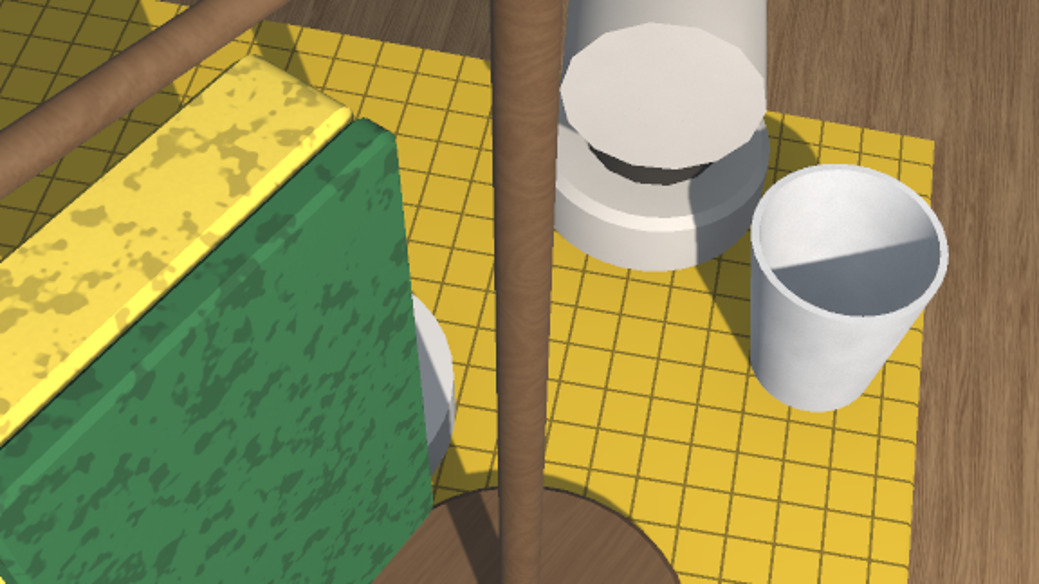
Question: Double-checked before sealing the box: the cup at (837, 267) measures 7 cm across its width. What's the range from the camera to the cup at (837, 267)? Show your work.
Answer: Physical size = 7.0 cm (your figure)
Opposite edges: (751, 288), (937, 288)
Size in the image = 937 - 751 = 186 px
Focal length ≈ 1430 px
Depth = focal length × physical size / size in the image = 1430 × 7.0 / 186 = 53.8 cm
